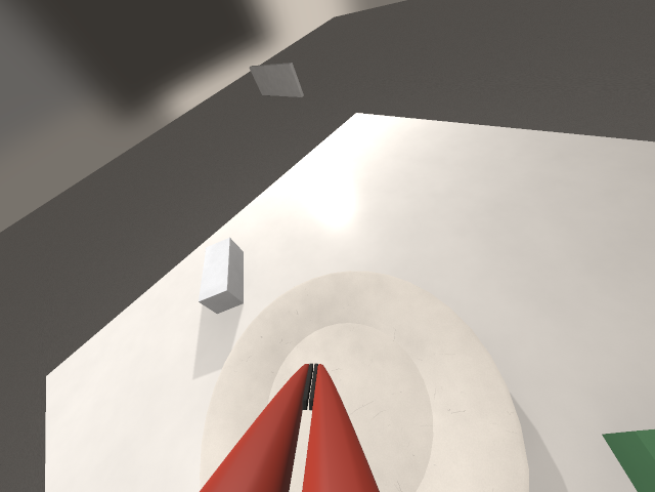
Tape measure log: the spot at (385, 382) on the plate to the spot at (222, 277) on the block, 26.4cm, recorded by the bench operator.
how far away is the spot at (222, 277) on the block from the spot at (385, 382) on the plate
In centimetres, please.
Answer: 26.4cm
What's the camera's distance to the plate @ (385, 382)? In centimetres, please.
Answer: 25.9cm
